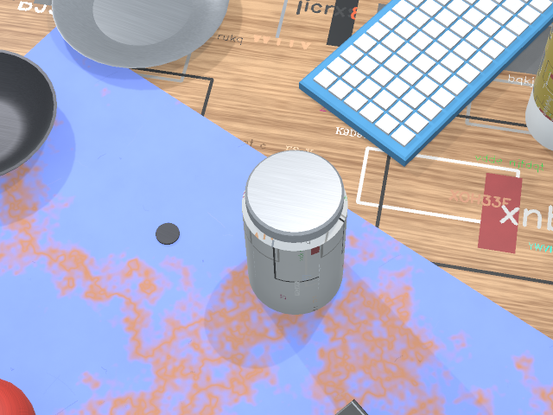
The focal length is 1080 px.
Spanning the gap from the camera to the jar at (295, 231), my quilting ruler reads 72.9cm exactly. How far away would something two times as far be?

145.8cm

